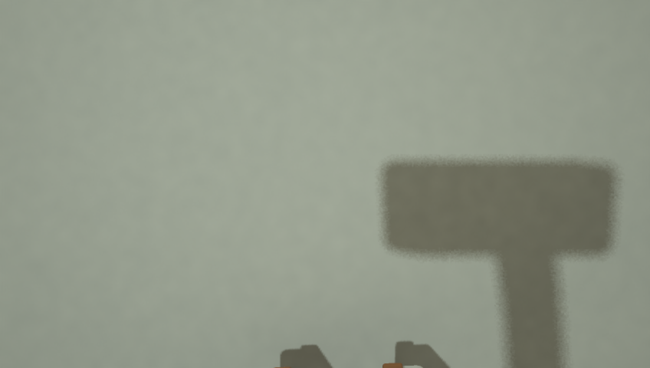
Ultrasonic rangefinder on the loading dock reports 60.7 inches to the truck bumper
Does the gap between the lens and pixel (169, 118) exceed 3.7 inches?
Yes.

